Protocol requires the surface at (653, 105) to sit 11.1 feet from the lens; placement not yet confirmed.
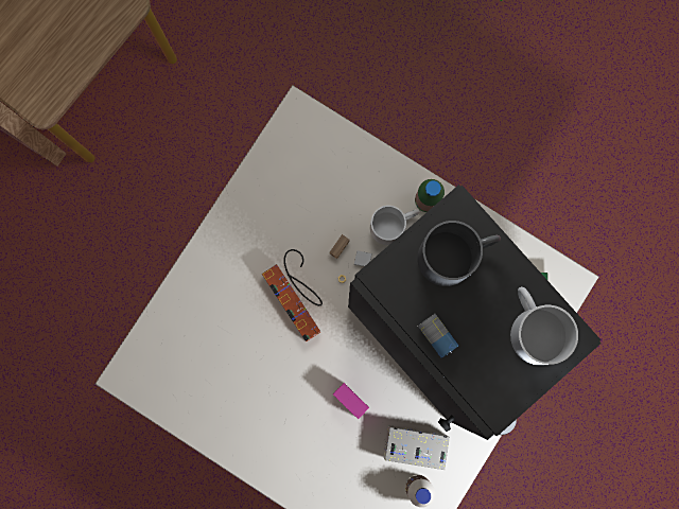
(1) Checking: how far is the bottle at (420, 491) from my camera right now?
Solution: 6.6 feet
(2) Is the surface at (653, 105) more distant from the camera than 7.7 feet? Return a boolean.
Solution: True
